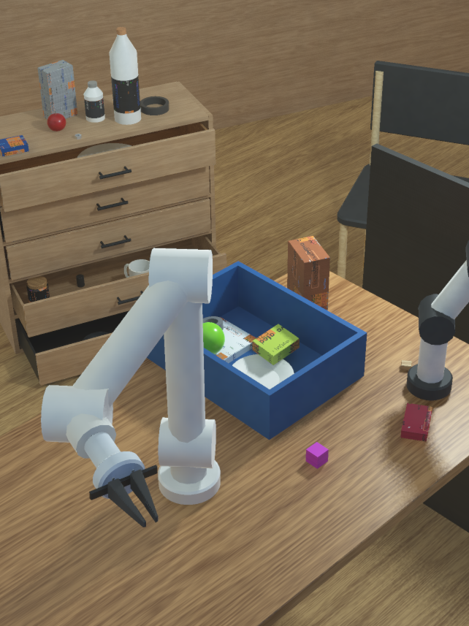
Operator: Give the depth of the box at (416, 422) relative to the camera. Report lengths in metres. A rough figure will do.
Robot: 2.4
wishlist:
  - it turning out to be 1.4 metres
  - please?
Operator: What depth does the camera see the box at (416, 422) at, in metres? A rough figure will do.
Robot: 2.4
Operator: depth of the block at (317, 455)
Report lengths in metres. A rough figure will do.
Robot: 2.3
